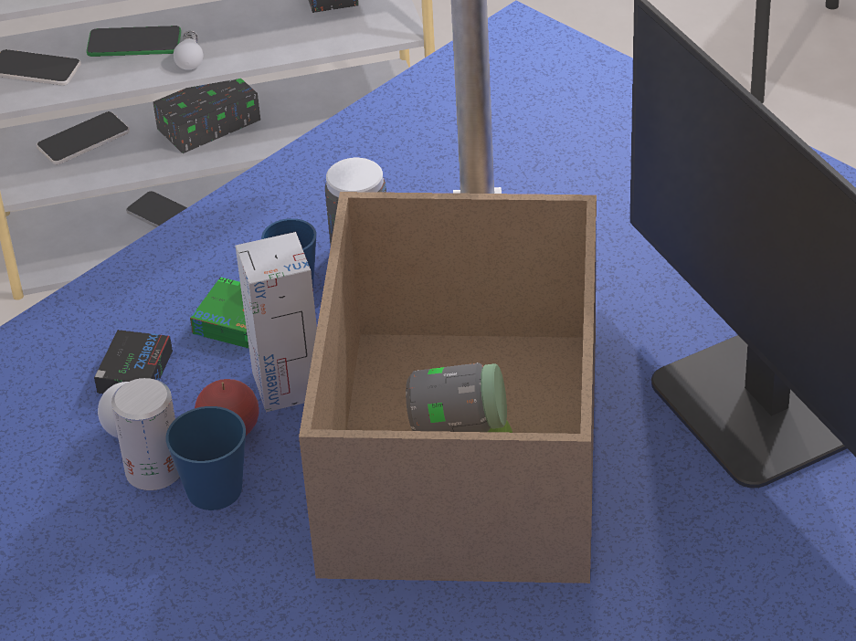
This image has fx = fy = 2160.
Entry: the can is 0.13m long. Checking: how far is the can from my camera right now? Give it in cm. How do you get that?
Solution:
Physical size ~ 13.0 cm (your figure)
Edge pixels: (137, 379), (157, 489)
Size in pixels = sqrt((157 - 137)**2 + (489 - 379)**2) = 112 px
Depth = focal length * physical size / size in pixels = 2160 * 13.0 / 112 = 250.7 cm
